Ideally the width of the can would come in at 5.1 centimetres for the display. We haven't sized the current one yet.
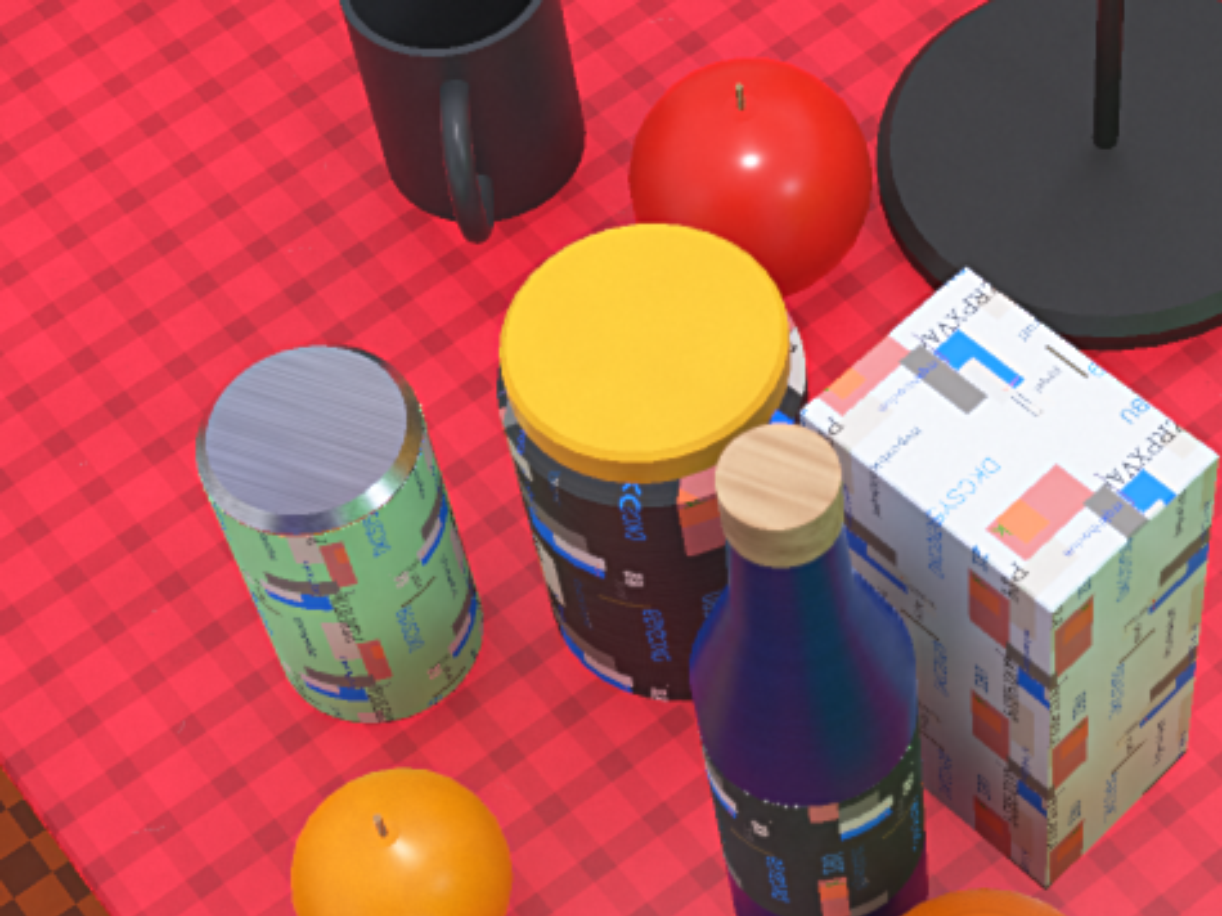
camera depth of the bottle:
75.8 centimetres
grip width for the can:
6.3 centimetres
